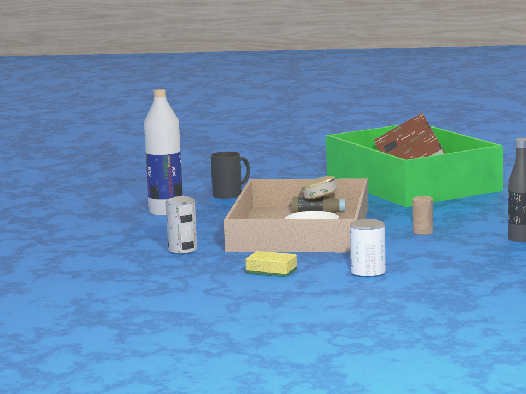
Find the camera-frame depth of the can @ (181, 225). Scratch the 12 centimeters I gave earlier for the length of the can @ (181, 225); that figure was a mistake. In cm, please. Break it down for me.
Actual span ≈ 13.0 cm
Edges: (179, 196), (183, 253)
Span in pixels = √((183 - 179)² + (253 - 196)²) = 57 px
Focal length ≈ 1360 px
Distance = focal length × actual span / span in pixels = 1360 × 13.0 / 57 = 310.2 cm
